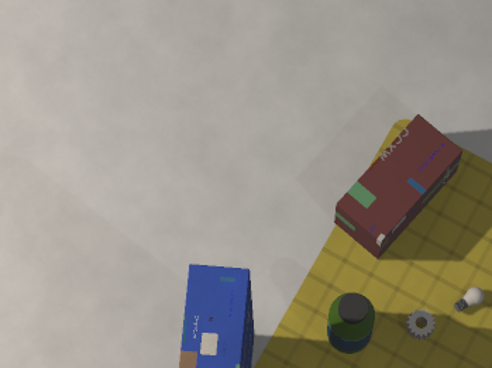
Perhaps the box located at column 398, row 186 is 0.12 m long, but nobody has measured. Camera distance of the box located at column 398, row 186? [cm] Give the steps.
Actual size: about 14.6 cm
Edges: (352, 236), (443, 134)
Size in pixels = sqrt((443 - 352)^2 + (236 - 134)^2) = 137 px
Focal length: about 1960 px
Depth = focal length * actual size / size in pixels = 1960 * 14.6 / 137 = 208.9 cm
